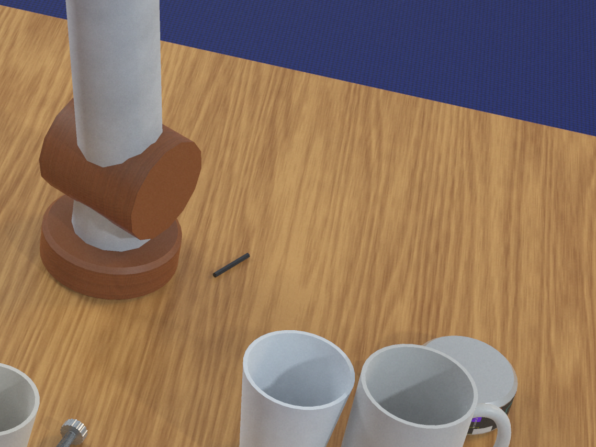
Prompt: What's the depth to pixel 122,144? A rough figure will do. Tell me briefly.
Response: 122 centimeters, roughly.

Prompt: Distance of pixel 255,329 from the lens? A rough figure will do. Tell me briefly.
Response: Maybe 130 centimeters.

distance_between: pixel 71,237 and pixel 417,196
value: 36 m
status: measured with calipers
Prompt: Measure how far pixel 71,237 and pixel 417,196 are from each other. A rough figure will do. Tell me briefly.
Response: About 36 centimeters, going by the photo. Is 36 m a typo?

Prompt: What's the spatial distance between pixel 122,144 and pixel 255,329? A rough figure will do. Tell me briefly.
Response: Somewhere around 20 centimeters.

